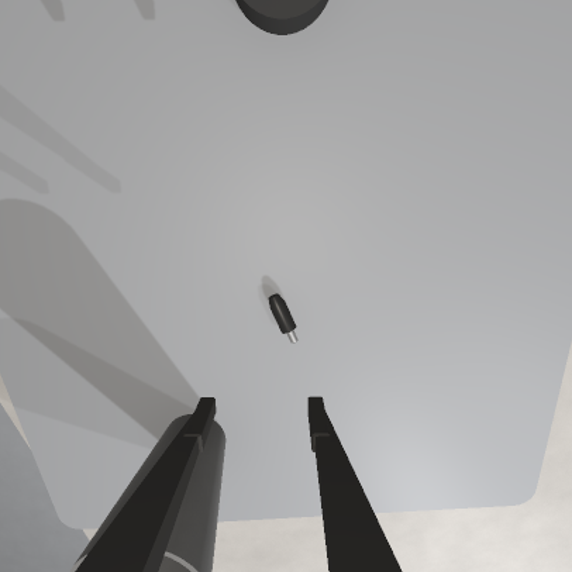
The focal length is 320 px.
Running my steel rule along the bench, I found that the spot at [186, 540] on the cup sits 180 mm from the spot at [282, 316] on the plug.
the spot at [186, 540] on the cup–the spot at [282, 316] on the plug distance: 180 mm
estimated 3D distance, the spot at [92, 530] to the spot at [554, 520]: 588 mm
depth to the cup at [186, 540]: 206 mm
